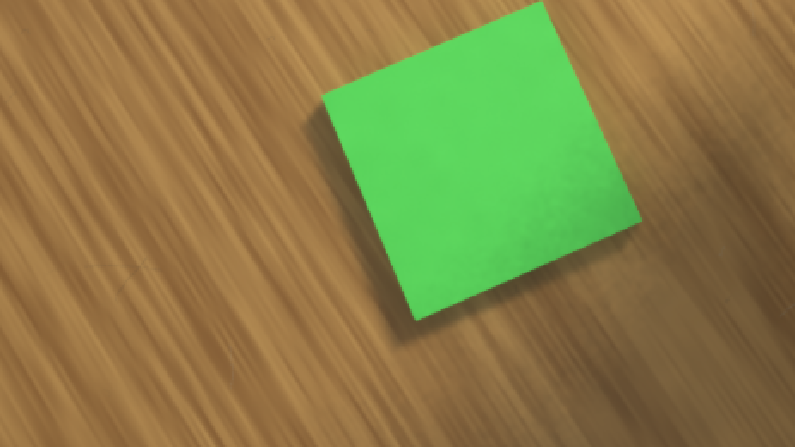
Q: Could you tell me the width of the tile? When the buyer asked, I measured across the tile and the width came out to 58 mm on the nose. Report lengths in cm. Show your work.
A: True size ≈ 5.8 cm (from the question)
Answer: 5.8 cm
